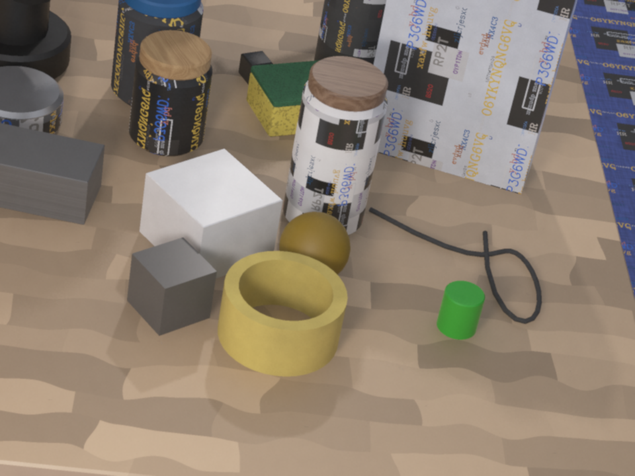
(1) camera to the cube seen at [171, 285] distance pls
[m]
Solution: 1.32
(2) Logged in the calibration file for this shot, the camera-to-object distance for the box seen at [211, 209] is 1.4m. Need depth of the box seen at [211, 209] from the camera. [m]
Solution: 1.4
